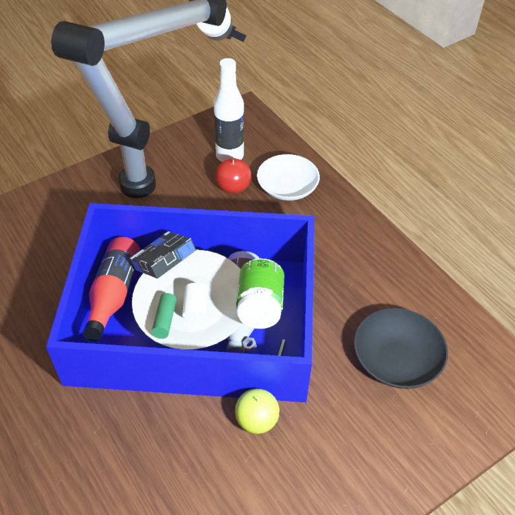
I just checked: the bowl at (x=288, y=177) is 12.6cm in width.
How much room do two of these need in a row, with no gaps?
25.2cm

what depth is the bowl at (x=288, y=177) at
approx. 143.9cm

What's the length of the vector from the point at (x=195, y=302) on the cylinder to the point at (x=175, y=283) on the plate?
approx. 8.6cm

